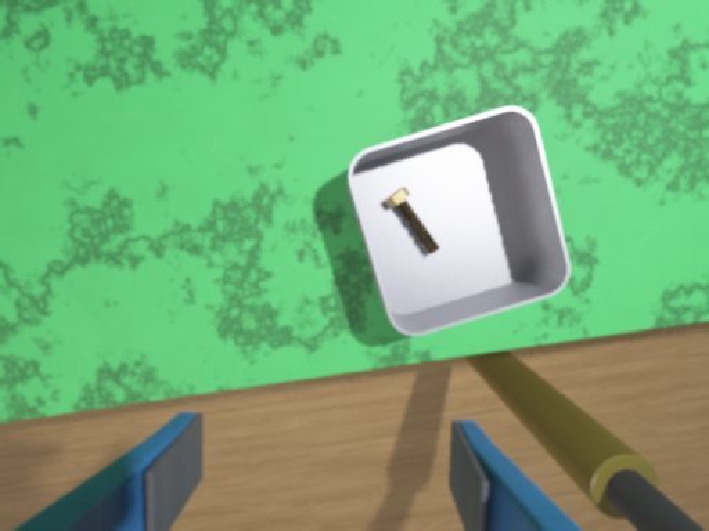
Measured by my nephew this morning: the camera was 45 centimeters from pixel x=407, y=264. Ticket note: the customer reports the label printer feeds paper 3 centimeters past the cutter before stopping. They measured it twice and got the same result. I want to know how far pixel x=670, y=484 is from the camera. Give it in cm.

133.9 centimeters

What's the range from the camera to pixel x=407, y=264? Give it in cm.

45 centimeters

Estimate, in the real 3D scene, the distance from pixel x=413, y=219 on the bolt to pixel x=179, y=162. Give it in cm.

24.7 centimeters

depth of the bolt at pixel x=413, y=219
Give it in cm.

42.8 centimeters

